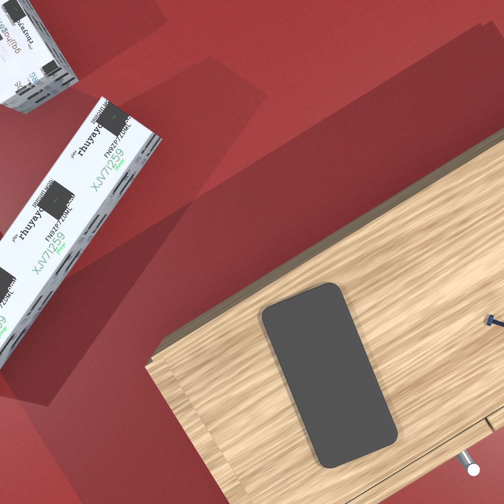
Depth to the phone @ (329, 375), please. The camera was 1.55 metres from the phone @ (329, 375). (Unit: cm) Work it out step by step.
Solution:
Distance = 155.0 cm (from the question)
So the depth is 155.0 cm.
